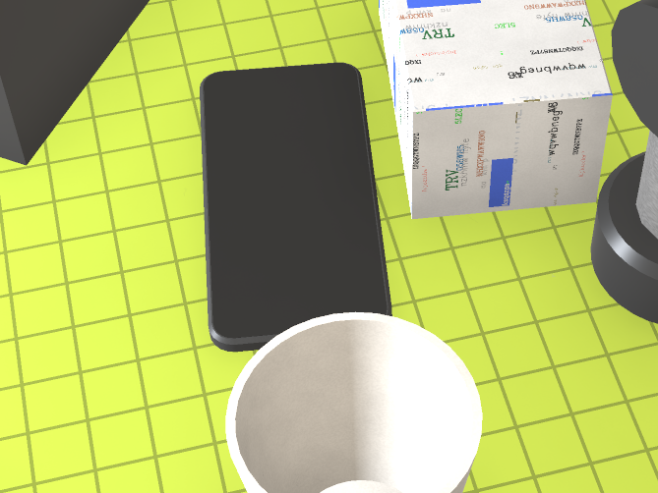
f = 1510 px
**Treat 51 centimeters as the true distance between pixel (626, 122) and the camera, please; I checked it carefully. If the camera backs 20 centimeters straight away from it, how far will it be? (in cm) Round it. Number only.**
71

